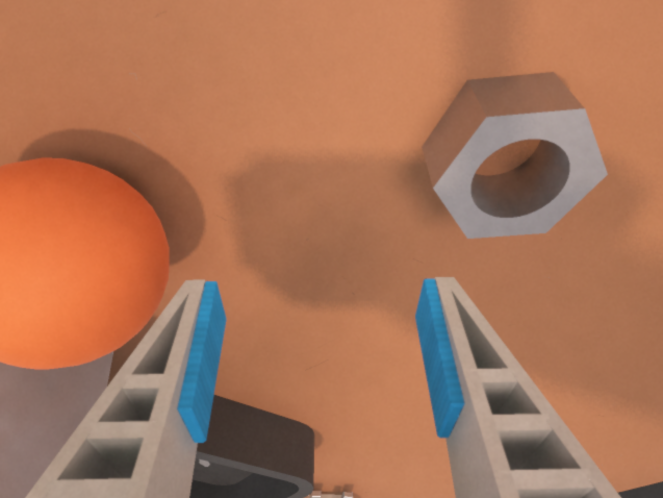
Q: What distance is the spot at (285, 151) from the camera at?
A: 136 mm
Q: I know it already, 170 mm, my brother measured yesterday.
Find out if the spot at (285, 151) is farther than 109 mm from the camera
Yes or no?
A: yes
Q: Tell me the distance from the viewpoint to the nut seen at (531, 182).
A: 166 mm
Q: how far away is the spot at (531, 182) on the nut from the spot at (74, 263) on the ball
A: 152 mm
